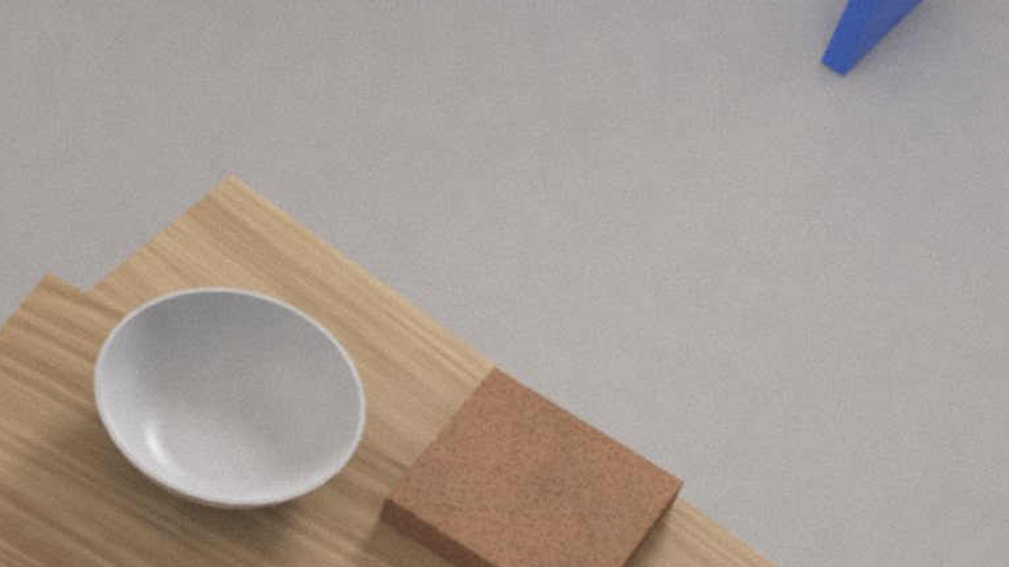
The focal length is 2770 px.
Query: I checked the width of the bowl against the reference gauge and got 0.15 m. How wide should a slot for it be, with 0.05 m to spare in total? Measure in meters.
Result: That would be 0.2 m.
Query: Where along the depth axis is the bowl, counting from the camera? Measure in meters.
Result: Depth: 1.58 m.
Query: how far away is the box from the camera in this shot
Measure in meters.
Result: The camera is 1.55 m from the box.
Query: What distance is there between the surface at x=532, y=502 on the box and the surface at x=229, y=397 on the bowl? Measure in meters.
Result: 0.18 m
